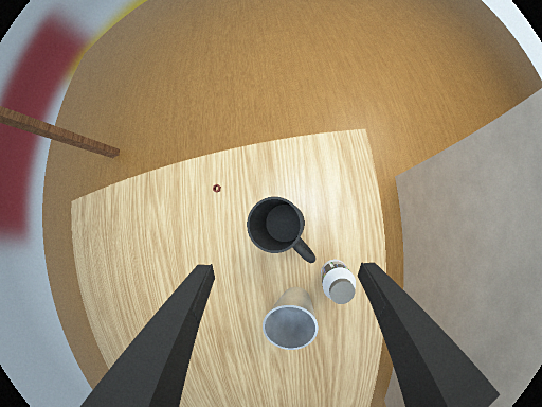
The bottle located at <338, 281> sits 20.8 cm from the camera.
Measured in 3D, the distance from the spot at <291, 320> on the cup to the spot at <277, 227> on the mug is 15.3 cm.
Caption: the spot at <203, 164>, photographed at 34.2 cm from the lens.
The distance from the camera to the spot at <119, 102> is 133.3 cm.
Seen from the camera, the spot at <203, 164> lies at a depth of 34.2 cm.
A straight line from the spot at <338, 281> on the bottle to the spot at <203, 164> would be 29.2 cm long.
